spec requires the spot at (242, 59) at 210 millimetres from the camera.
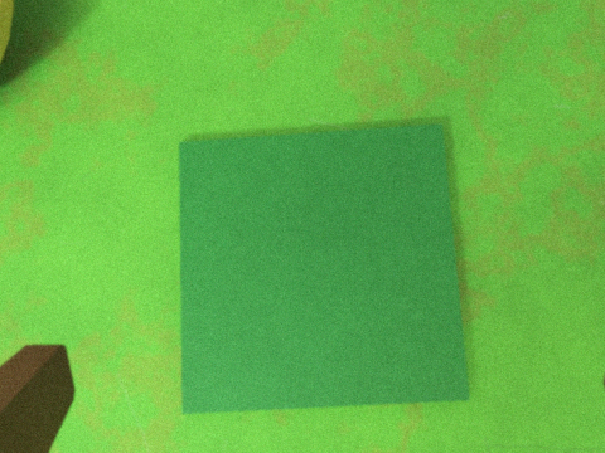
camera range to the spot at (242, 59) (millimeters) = 233
